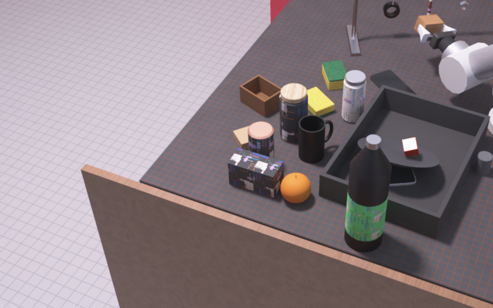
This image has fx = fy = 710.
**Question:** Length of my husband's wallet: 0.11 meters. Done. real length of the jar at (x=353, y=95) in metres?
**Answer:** 0.15 meters

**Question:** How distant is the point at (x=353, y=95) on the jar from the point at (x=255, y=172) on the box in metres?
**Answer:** 0.37 meters

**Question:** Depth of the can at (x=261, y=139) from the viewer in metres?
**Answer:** 1.75 meters

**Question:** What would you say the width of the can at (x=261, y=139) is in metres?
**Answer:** 0.06 meters

